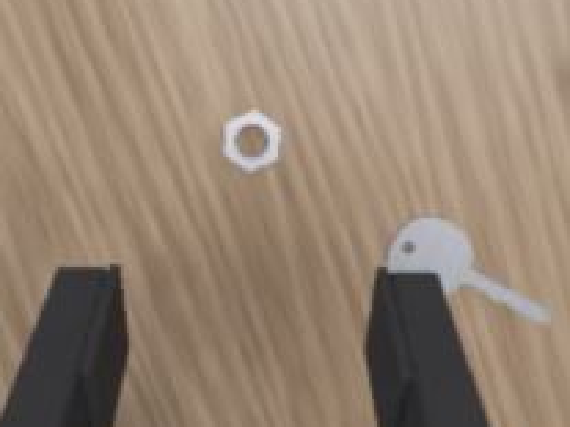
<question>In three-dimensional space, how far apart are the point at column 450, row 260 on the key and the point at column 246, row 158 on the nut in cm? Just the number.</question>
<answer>7.1</answer>
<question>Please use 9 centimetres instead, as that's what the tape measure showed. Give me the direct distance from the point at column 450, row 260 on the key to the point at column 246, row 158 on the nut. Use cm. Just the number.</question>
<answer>9</answer>
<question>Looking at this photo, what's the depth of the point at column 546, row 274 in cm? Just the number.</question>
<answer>27.4</answer>
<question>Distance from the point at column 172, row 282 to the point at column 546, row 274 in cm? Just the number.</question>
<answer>15.1</answer>
